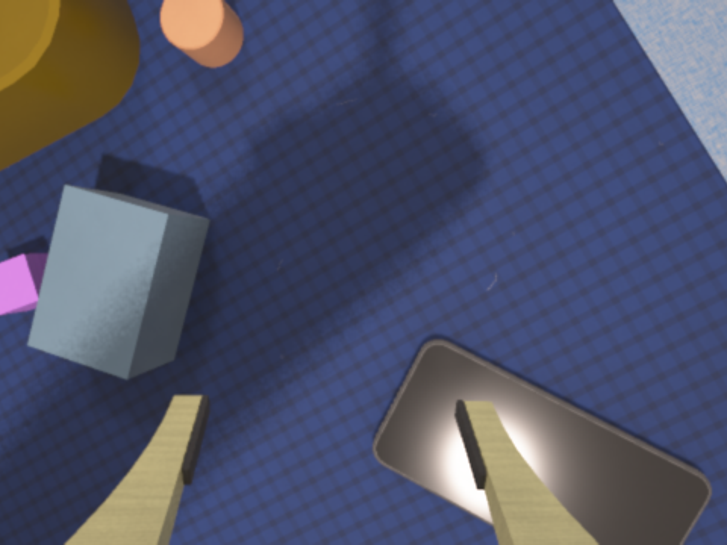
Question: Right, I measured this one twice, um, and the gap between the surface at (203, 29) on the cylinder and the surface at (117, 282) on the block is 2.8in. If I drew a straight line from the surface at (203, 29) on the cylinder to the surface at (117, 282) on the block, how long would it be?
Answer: 2.8in

